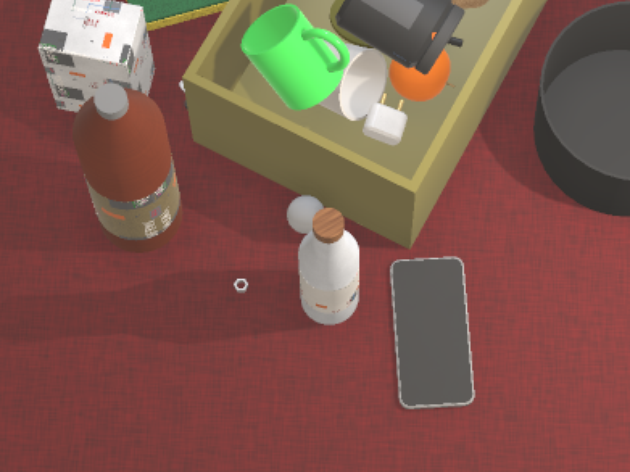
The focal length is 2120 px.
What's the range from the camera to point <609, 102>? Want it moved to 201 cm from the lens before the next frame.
227 cm

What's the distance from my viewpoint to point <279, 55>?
210 cm

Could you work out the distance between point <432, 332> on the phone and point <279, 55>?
33 cm

